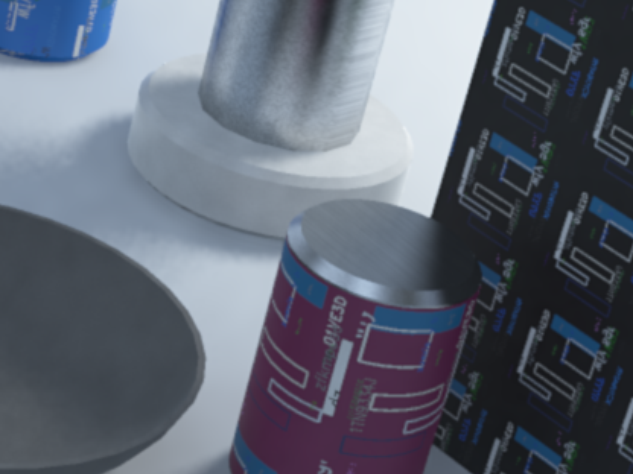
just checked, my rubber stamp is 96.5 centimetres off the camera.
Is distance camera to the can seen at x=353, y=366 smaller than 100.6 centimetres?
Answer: yes
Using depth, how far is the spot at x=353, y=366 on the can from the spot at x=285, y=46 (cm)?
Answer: 25.8 centimetres
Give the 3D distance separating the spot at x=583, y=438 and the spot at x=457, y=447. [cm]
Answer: 6.7 centimetres
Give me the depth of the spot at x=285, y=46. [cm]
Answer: 106 centimetres
